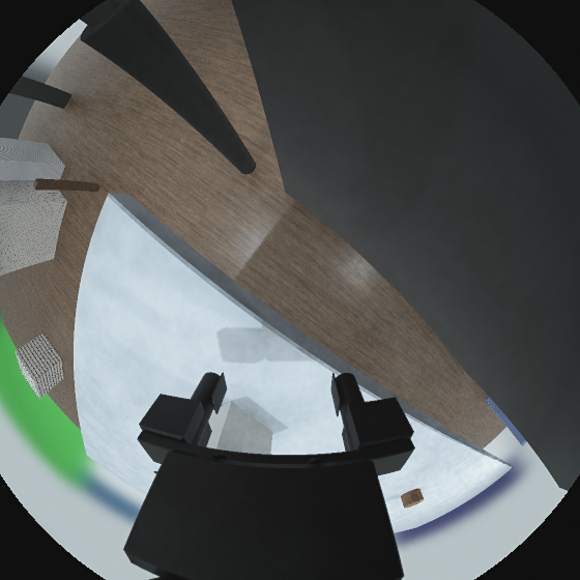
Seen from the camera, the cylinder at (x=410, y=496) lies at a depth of 0.23 metres.
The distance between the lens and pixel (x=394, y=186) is 0.203 metres.
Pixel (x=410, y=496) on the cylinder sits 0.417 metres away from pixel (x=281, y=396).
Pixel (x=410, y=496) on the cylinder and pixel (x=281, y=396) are 0.417 metres apart.
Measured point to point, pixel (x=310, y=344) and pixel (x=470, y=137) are 0.177 metres apart.
